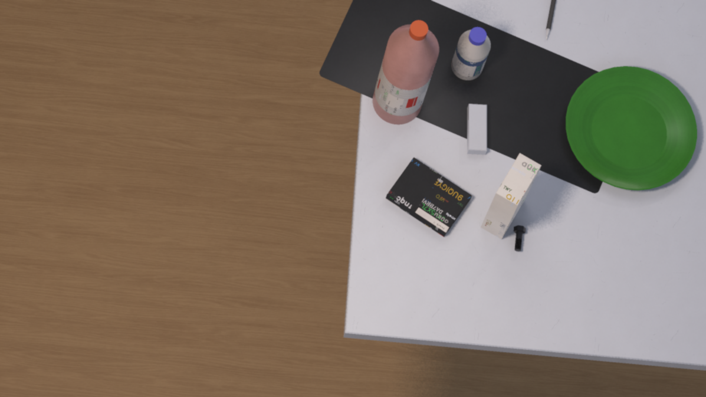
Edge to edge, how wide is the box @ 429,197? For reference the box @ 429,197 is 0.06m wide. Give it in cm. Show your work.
Physical size ≈ 6.0 cm, as given
There's nothing to calculate: the width is 6.0 cm.
